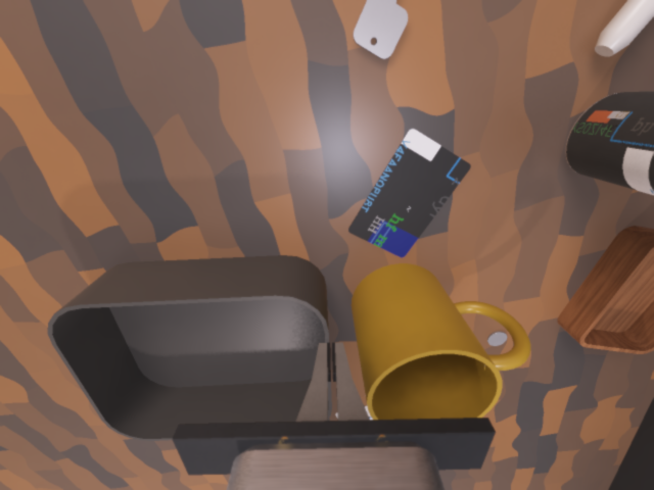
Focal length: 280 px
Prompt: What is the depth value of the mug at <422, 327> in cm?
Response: 17.3 cm.

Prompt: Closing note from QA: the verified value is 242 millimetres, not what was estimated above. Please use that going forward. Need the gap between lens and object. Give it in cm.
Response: 24.2 cm.

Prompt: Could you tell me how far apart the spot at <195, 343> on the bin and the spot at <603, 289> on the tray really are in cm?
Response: 50.3 cm.

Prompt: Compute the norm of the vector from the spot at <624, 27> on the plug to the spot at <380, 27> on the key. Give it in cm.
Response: 18.6 cm.

